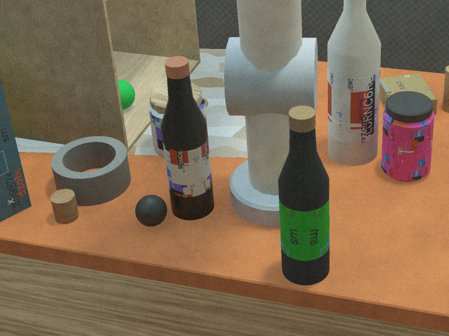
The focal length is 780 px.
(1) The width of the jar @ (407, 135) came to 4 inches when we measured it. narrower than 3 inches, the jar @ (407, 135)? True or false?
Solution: False
